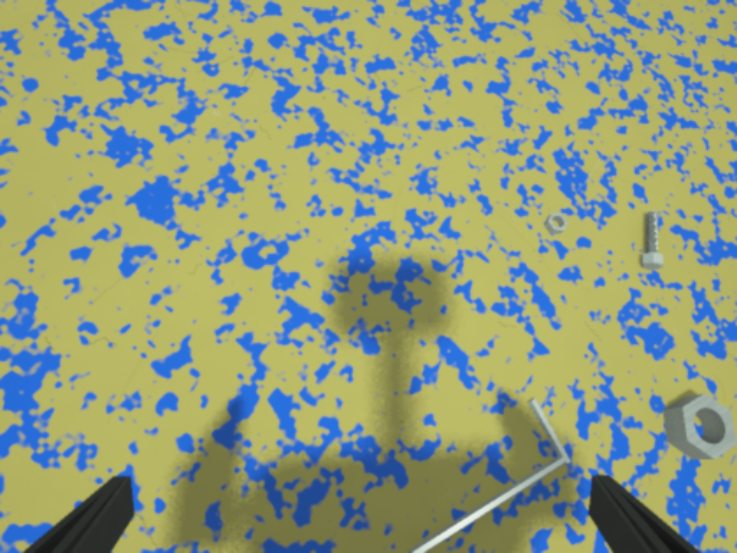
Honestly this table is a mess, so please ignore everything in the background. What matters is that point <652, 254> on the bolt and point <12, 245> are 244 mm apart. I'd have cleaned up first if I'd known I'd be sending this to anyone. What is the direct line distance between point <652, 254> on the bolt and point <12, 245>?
From what you told me, 244 mm.
